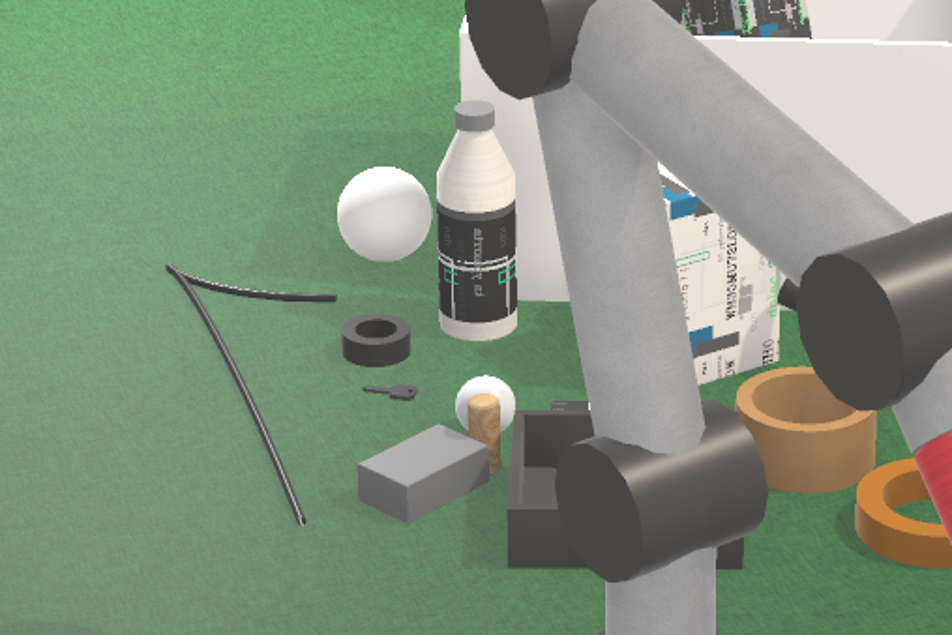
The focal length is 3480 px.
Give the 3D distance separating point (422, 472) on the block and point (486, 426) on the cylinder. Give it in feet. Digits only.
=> 0.2
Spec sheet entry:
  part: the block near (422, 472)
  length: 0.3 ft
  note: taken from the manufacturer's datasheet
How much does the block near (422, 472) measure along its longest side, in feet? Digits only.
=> 0.3
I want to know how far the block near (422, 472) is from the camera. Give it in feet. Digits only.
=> 7.8
